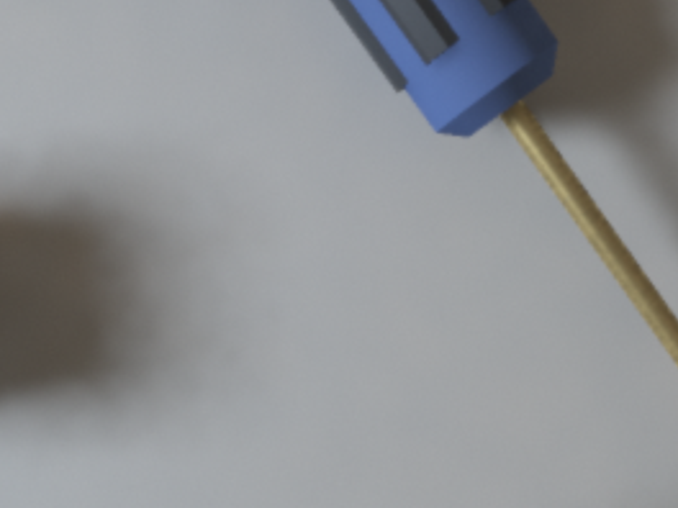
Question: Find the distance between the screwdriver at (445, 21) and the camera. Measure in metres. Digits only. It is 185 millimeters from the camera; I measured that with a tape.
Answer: 0.185

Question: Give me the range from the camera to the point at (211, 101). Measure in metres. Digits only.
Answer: 0.217

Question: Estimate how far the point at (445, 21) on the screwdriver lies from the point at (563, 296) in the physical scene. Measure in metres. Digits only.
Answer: 0.06

